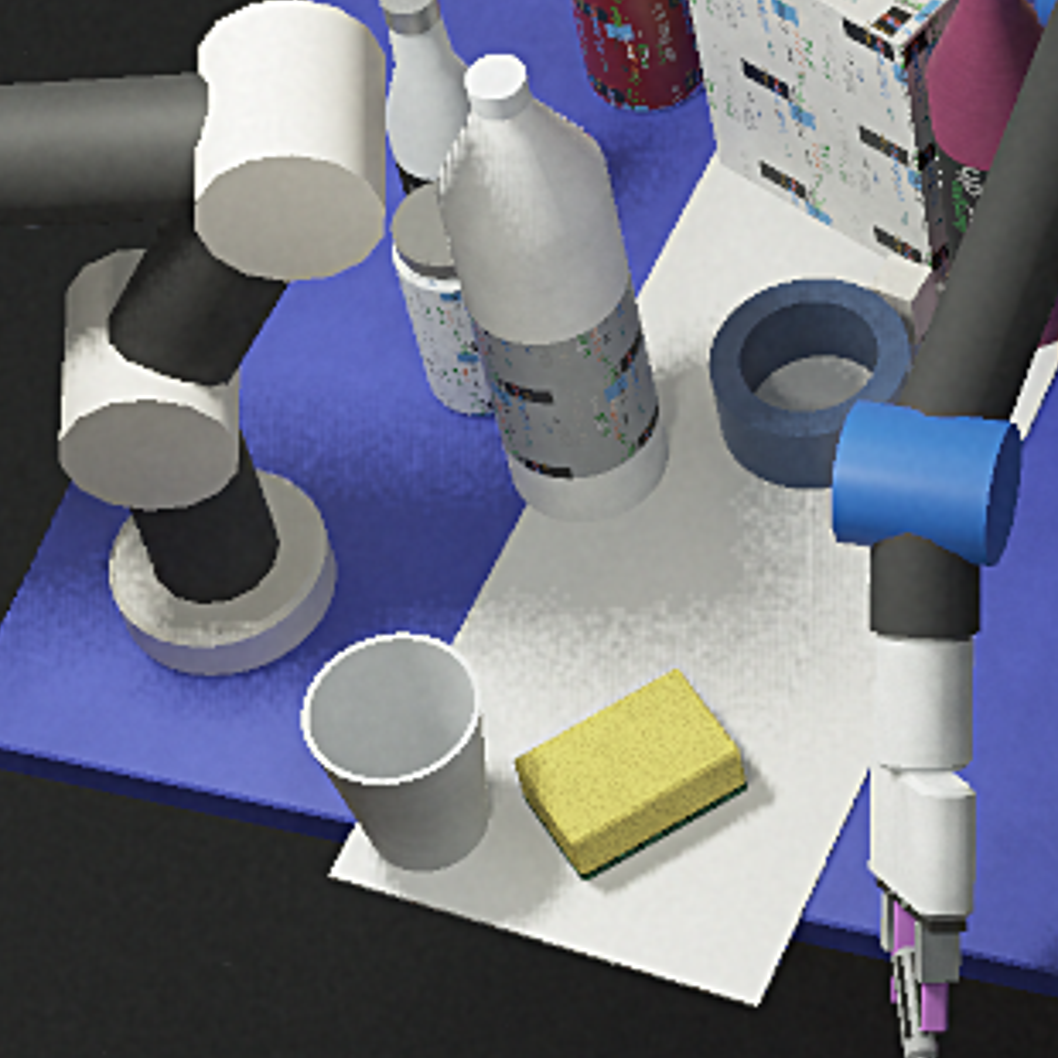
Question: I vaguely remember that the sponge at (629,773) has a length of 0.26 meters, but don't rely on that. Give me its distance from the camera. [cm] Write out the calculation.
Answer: True span ≈ 10.4 cm
Edges: (544, 823), (719, 724)
Span in pixels = √((719 − 544)² + (823 − 724)²) = 201 px
Focal length ≈ 4490 px
Depth = focal length × true span ÷ span in pixels = 4490 × 10.4 ÷ 201 = 232.3 cm
